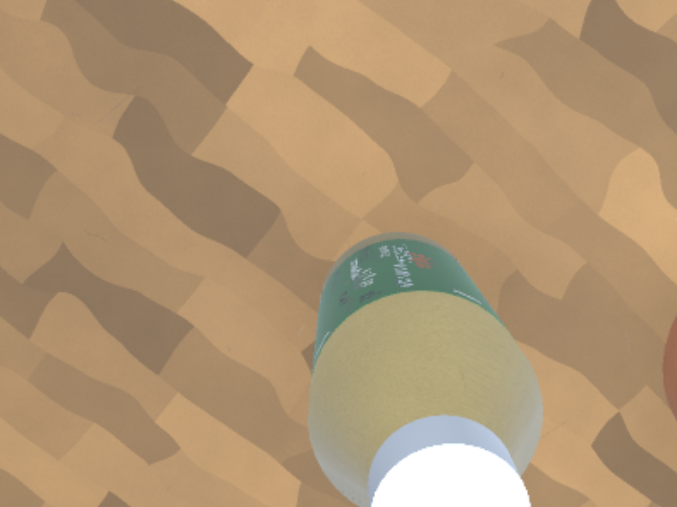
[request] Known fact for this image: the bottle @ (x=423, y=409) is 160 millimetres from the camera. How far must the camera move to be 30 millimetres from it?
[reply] 130 millimetres
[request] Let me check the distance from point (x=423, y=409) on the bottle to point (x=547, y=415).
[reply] 160 millimetres
